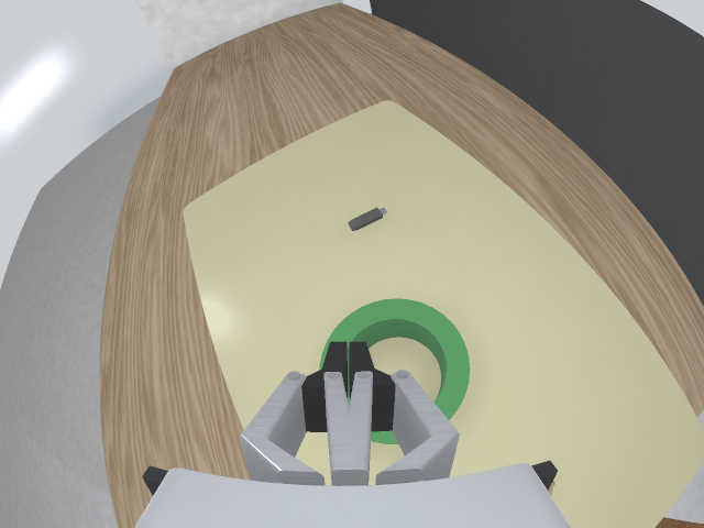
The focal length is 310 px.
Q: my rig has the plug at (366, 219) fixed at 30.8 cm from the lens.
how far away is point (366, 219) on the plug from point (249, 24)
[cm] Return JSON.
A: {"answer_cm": 108.9}
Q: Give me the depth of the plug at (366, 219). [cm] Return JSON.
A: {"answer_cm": 30.8}
